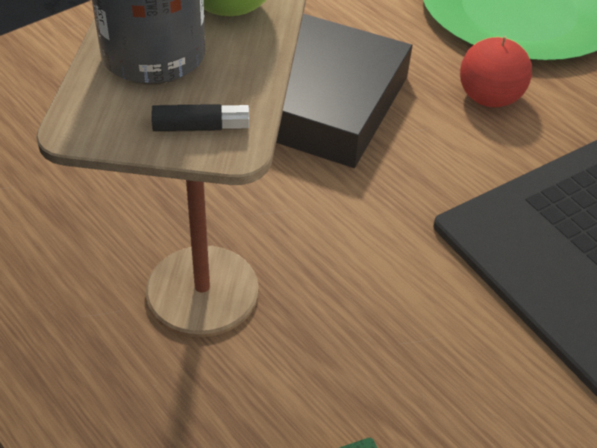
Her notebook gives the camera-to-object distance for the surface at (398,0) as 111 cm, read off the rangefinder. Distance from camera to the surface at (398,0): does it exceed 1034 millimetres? Yes.
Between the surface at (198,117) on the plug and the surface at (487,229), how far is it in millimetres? Roughly 397 millimetres.
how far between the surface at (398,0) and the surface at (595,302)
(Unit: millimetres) Roughly 513 millimetres.
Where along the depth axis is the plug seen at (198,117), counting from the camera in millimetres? Roughly 518 millimetres.
